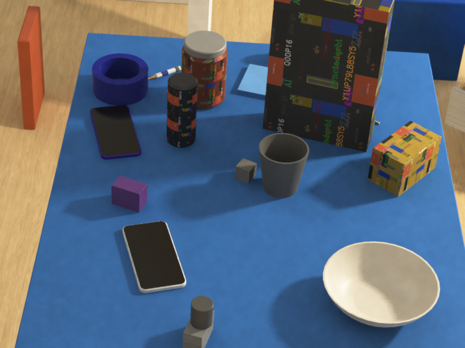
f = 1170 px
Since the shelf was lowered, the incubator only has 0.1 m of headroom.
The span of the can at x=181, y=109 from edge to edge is 0.05 m.
